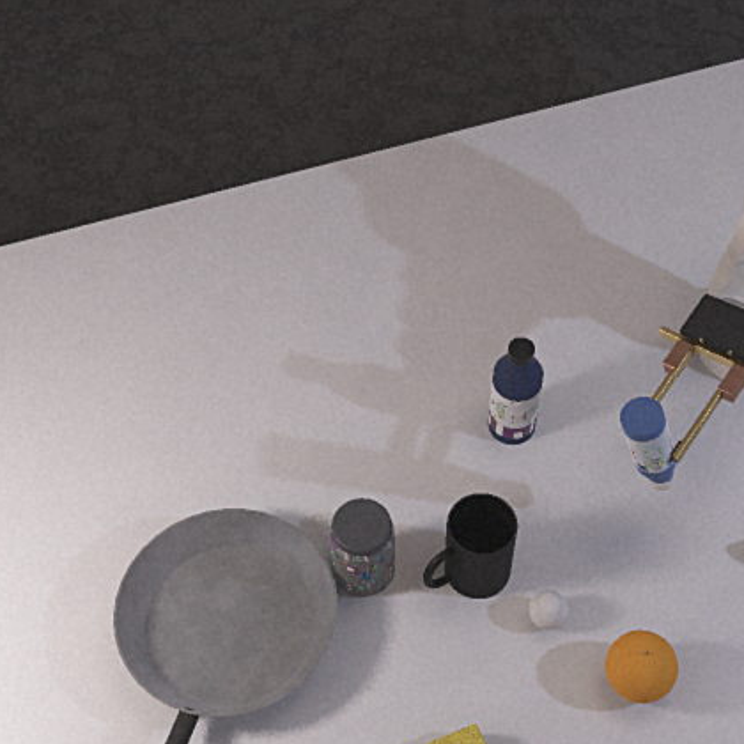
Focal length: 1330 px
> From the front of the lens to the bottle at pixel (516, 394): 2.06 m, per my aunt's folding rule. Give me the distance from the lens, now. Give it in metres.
2.06 m.
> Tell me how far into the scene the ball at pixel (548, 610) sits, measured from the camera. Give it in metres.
That's 1.97 m.
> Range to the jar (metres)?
1.91 m.
